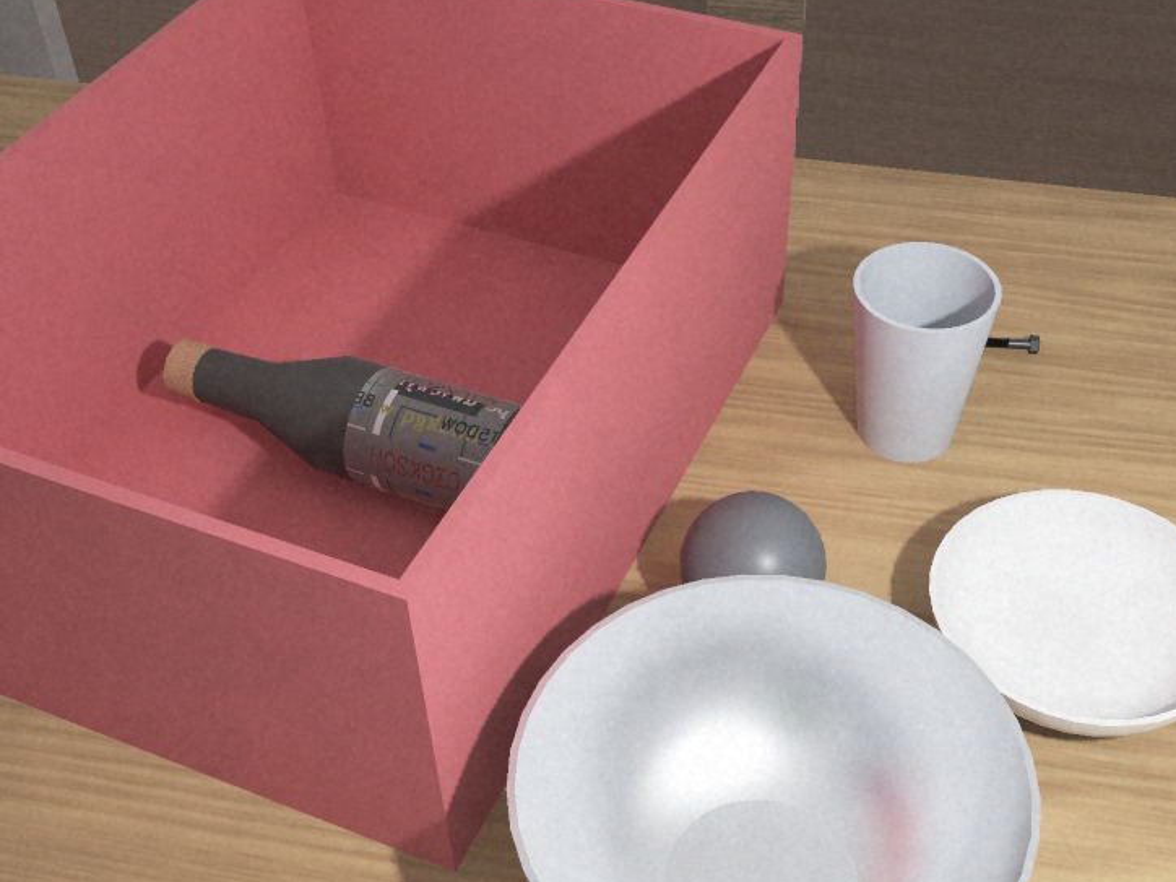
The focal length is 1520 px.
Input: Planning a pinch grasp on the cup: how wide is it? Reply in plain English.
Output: 62 millimetres, roughly.
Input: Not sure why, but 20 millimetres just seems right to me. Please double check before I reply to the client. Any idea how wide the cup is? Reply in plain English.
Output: About 62 millimetres across.
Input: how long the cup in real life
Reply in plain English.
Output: Roughly 109 millimetres at its longest.
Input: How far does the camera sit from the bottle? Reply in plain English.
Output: It's about 729 millimetres away.
